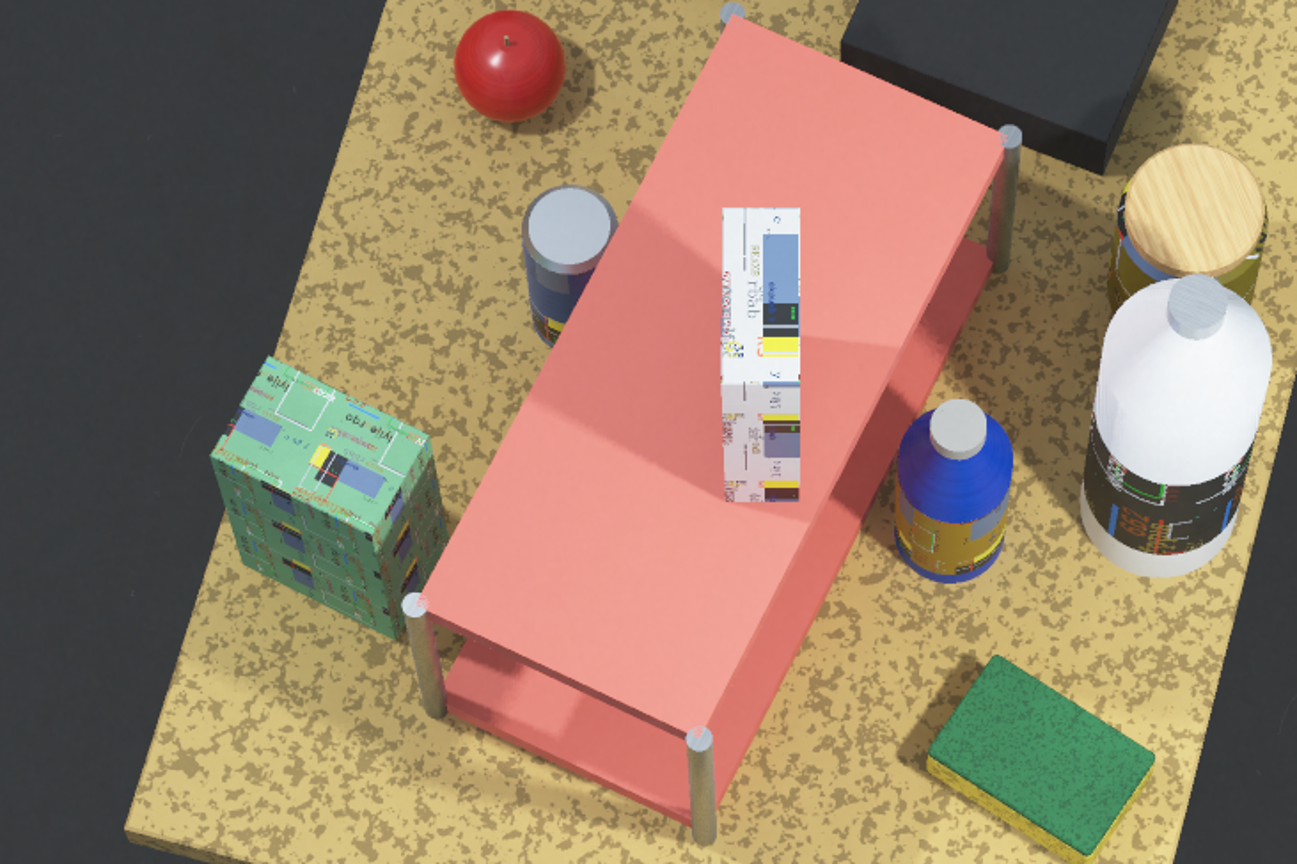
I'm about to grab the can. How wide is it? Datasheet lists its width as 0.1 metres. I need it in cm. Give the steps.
Physical span = 10.0 cm (given)
No estimate is needed, so the answer is 10.0 cm.
